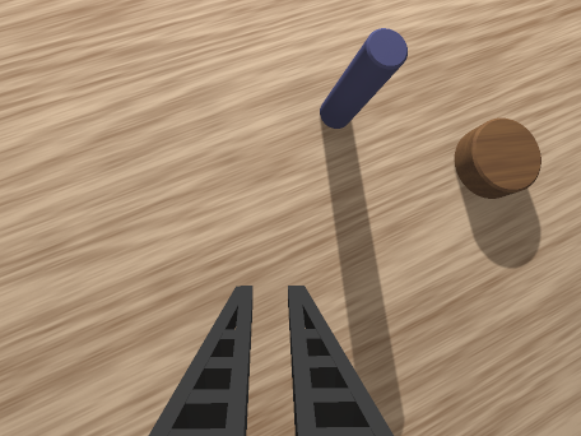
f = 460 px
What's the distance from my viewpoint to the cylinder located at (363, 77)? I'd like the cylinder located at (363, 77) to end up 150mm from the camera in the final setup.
216mm
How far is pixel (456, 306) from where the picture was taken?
276mm
